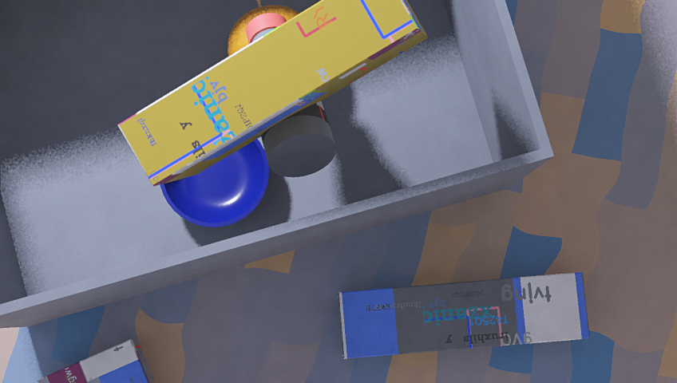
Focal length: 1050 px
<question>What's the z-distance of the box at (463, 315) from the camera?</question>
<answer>I'd say 75.9 centimeters.</answer>
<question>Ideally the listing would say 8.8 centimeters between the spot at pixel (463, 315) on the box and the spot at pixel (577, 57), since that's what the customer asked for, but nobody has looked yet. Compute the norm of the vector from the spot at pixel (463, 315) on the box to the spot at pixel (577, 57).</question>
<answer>Approximately 22.4 centimeters.</answer>
